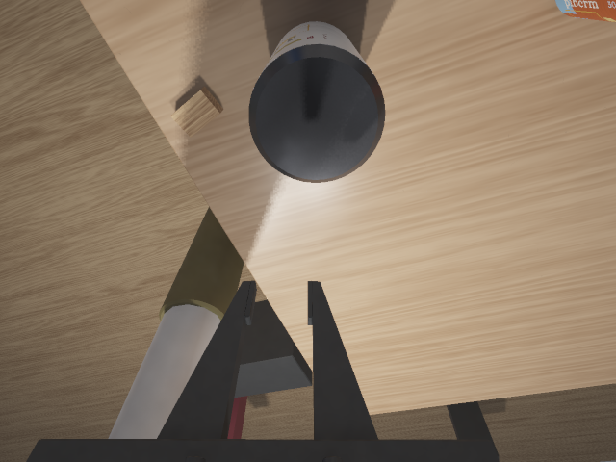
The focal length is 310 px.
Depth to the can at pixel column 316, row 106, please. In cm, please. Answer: 14.4 cm.
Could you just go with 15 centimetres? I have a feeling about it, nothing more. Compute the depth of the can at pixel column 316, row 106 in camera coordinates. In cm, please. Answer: 14.4 cm.
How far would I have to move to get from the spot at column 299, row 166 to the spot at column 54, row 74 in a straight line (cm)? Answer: 125.2 cm.
